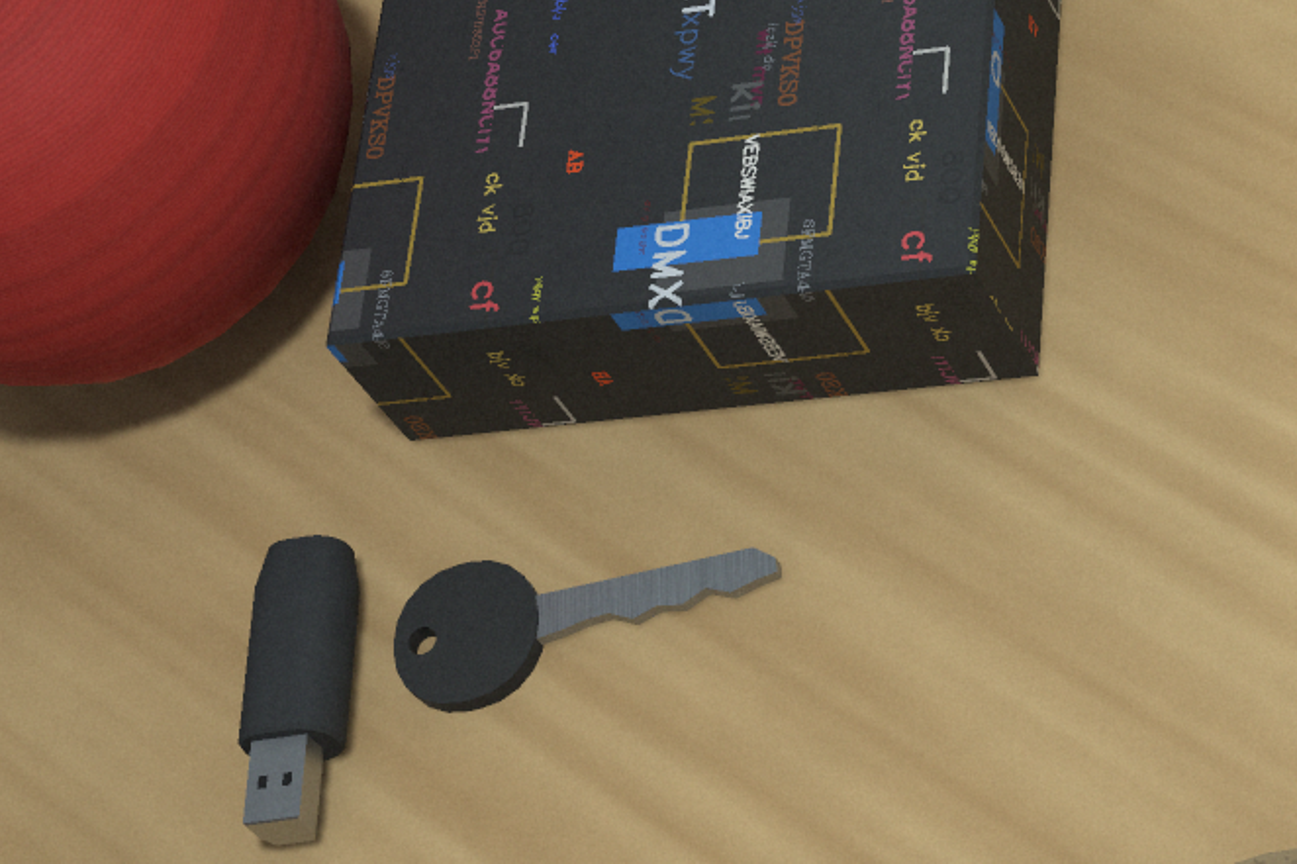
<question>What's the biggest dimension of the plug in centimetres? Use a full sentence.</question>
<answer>Along its longest axis, the plug measures 4.2 cm.</answer>
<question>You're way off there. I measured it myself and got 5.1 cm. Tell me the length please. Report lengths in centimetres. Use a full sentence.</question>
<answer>The overall length of the plug works out to 5.1 cm.</answer>
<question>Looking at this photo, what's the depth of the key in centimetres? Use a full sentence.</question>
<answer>The z-distance from the camera to the key is 65.2 cm.</answer>
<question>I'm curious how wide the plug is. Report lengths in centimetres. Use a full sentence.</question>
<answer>In reality, the plug is 1.7 cm wide.</answer>
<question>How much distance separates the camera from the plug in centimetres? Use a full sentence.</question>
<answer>The camera sees the plug at a depth of 64.8 cm.</answer>
